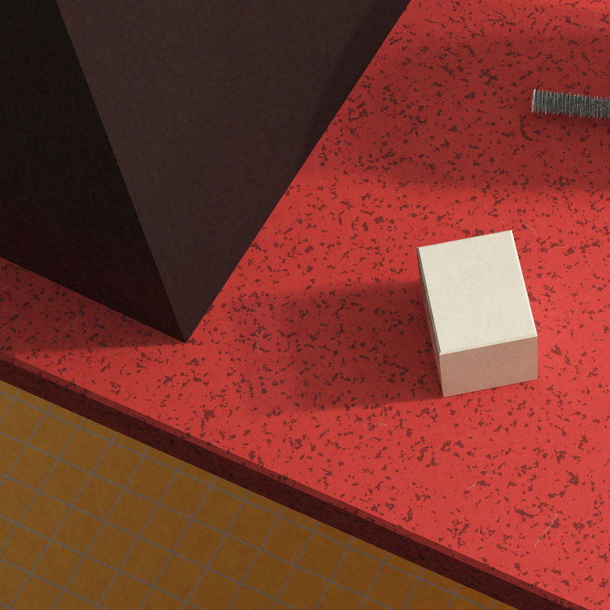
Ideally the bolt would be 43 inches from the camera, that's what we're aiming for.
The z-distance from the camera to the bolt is 29 inches.
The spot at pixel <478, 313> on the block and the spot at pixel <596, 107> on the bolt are 5 inches apart.
